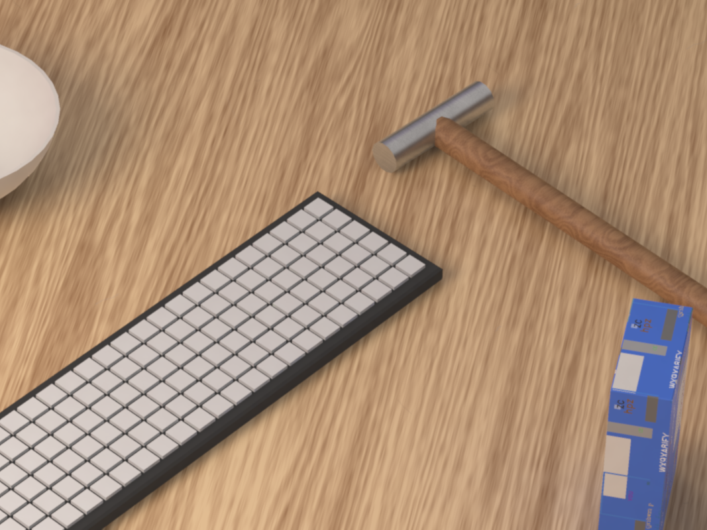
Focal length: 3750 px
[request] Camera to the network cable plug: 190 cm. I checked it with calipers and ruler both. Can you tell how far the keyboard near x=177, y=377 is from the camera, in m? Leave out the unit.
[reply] 2.74
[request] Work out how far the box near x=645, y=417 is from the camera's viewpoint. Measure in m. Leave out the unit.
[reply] 2.54
